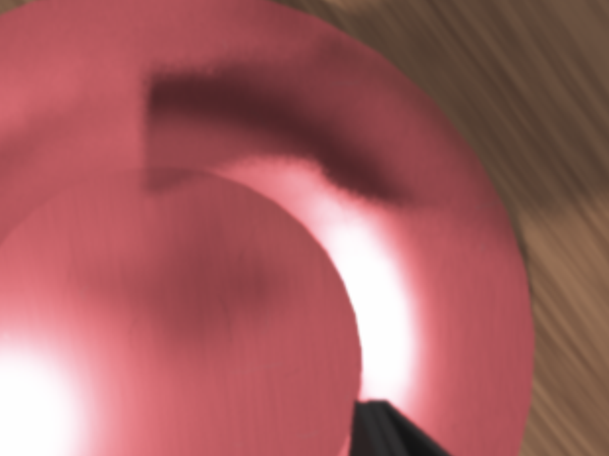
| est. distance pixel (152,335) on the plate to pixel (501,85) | 11.9 centimeters |
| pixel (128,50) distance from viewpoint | 16.3 centimeters |
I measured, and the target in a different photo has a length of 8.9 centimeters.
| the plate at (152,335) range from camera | 17.6 centimeters |
